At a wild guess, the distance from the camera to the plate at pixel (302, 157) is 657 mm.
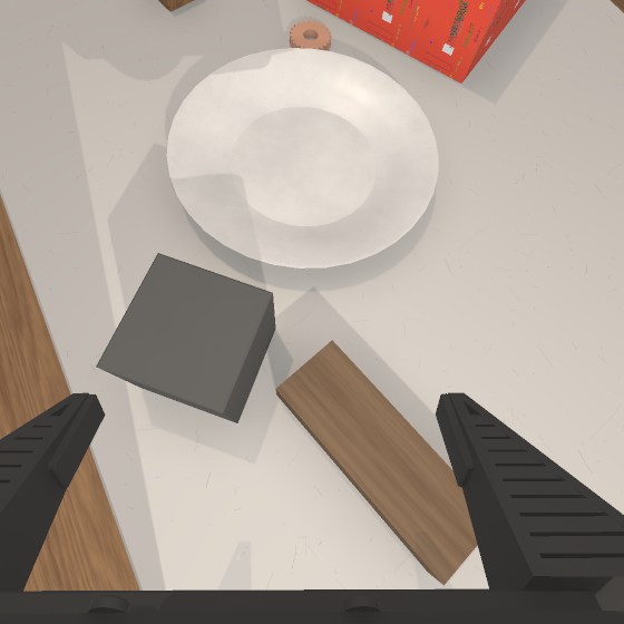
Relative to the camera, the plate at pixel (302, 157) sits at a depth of 314 mm.
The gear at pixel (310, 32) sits 359 mm from the camera.
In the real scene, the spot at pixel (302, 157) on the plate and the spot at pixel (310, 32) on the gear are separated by 136 mm, point to point.
